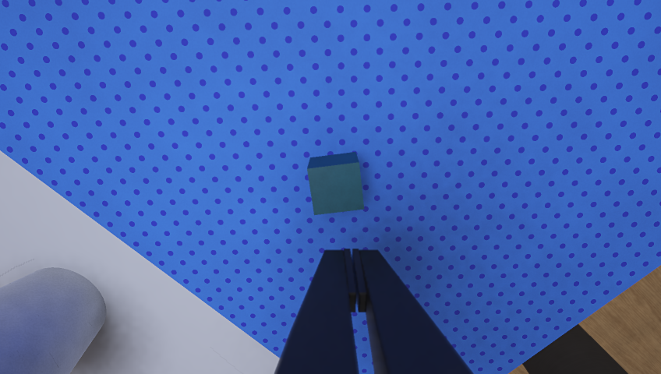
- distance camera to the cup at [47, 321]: 17 cm
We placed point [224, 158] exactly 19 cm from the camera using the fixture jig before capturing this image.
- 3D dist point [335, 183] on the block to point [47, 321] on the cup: 16 cm
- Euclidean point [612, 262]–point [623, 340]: 137 cm
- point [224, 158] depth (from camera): 19 cm
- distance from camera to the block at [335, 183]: 17 cm
